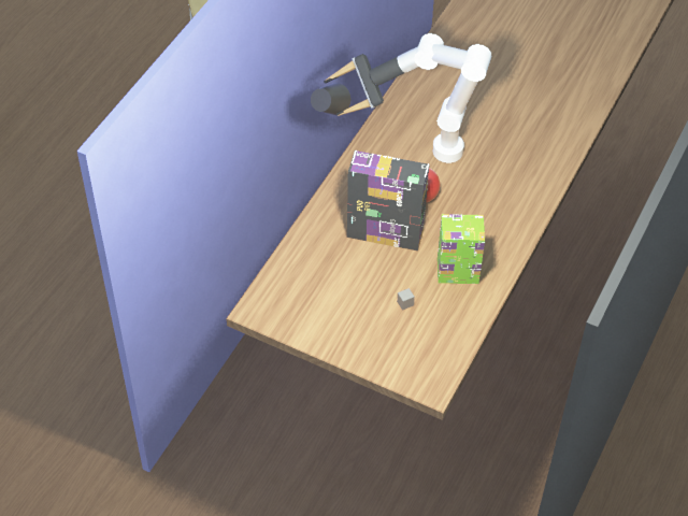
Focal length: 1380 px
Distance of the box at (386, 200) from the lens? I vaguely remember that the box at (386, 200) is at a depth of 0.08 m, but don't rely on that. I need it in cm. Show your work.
Actual size: about 16.6 cm
Edge pixels: (347, 193), (424, 207)
Size in pixels = sqrt((424 - 347)^2 + (207 - 193)^2) = 78 px
Depth = focal length * actual size / size in pixels = 1380 * 16.6 / 78 = 293.7 cm
